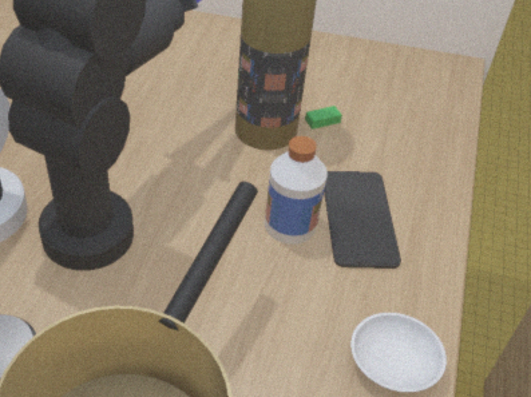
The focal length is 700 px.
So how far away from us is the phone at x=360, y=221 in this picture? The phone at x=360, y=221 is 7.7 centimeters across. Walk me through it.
Actual size = 7.7 cm, as given
Edge pixels: (329, 224), (390, 215)
Size in the image = √((390 − 329)² + (224 − 215)²) = 62 px
Distance from the camera = focal length × actual size / size in the image = 700 × 7.7 / 62 = 86.9 cm
